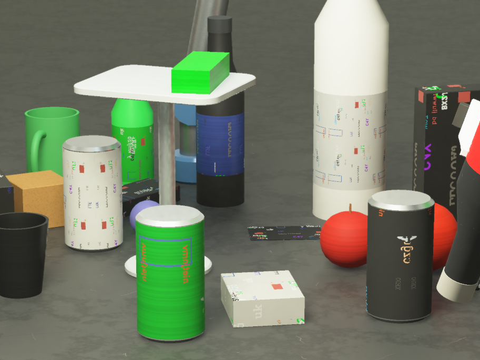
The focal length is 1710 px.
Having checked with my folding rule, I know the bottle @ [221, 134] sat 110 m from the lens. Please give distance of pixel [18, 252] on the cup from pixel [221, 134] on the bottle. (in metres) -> ~0.41 m
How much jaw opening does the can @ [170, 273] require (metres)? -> ~0.06 m
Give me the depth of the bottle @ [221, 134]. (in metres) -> 110 m can't be right. It looks like about 2.08 m.
